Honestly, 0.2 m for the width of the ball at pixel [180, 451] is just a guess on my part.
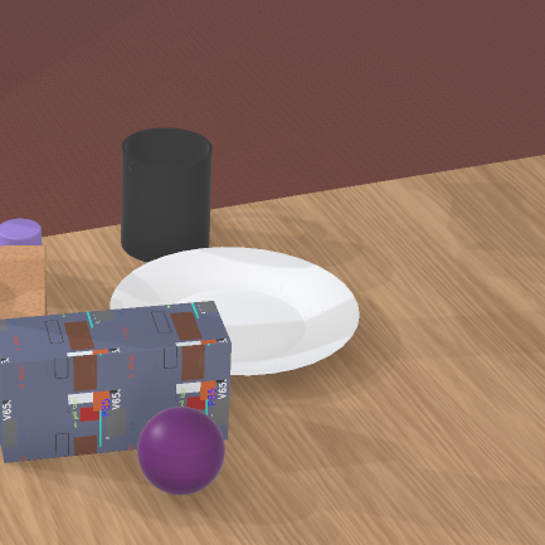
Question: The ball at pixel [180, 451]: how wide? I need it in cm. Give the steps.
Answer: Depth ≈ 143.2 cm
Edges: (137, 450), (224, 450)
Size in pixels = 224 - 137 = 87 px
Focal length ≈ 1920 px
True size = depth * size in pixels / focal length = 143.2 * 87 / 1920 = 6.5 cm
